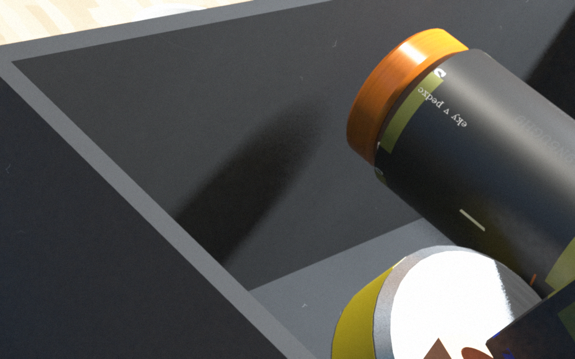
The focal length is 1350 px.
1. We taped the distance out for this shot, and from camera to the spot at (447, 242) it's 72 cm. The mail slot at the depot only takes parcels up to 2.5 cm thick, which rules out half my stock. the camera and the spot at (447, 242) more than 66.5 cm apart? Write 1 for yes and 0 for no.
1
